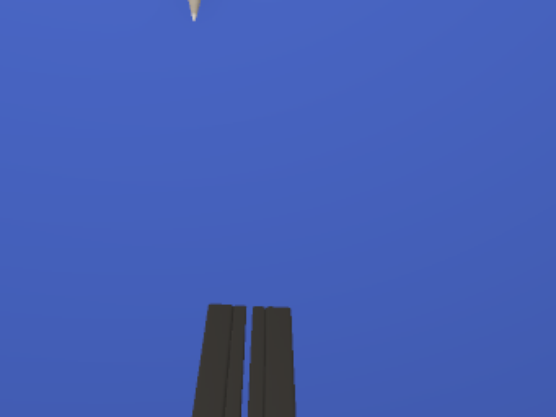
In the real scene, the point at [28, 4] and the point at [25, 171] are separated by 10 cm, point to point.
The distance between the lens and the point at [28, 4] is 37 cm.
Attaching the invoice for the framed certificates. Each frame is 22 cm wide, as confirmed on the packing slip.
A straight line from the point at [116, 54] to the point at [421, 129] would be 17 cm long.
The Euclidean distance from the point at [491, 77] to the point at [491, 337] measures 17 cm.
